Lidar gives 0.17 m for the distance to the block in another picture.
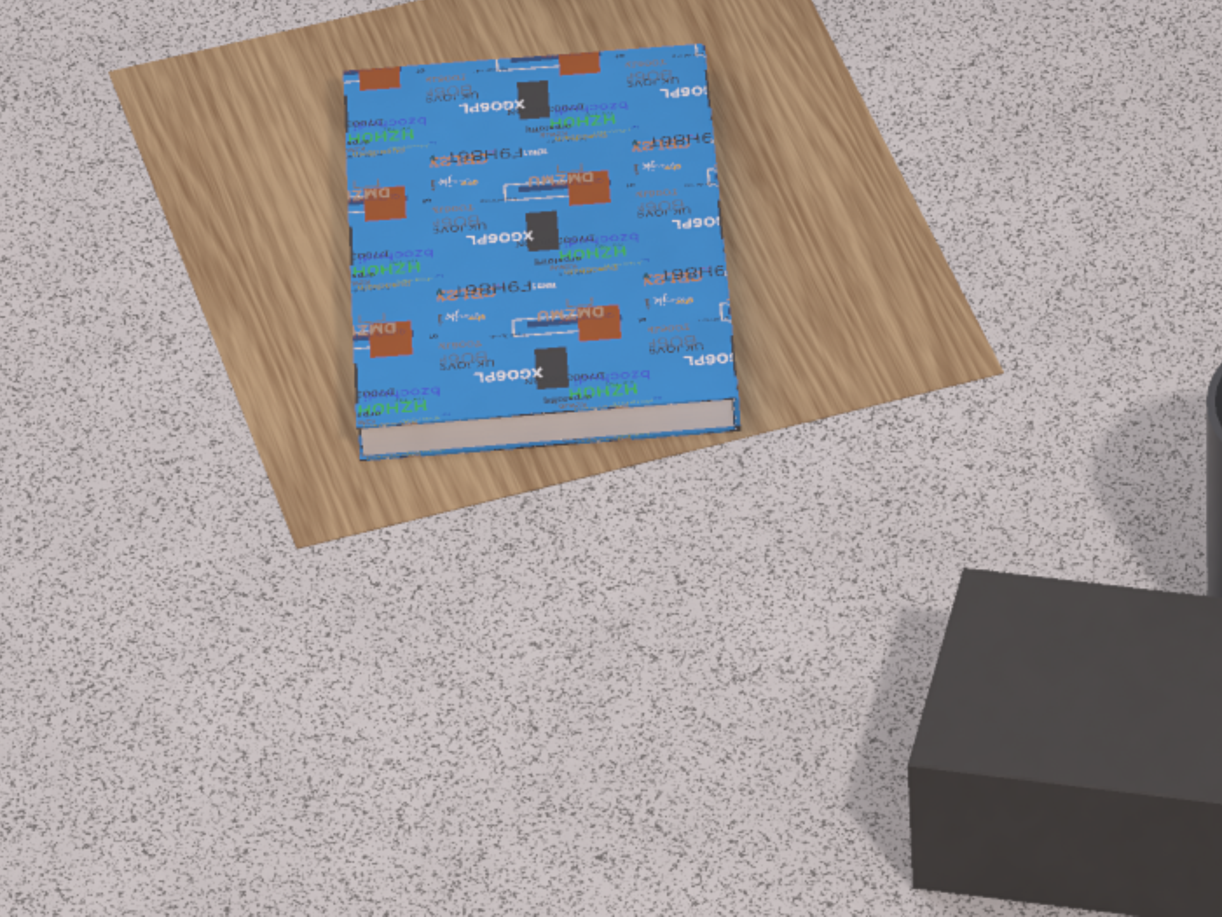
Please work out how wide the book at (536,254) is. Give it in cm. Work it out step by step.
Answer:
Depth ≈ 267.9 cm
Edges: (351, 266), (722, 237)
Size in the image = sqrt((722 - 351)^2 + (266 - 237)^2) = 372 px
Focal length ≈ 7170 px
Real size = depth * size in the image / focal length = 267.9 * 372 / 7170 = 13.9 cm
